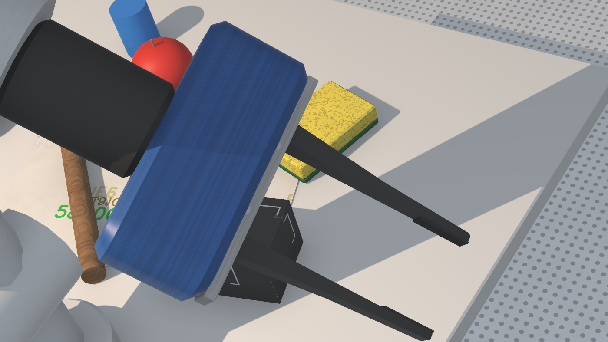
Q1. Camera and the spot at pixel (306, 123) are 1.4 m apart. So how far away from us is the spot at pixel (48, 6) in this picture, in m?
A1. 0.598 metres.

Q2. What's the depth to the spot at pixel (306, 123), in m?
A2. 1.4 metres.

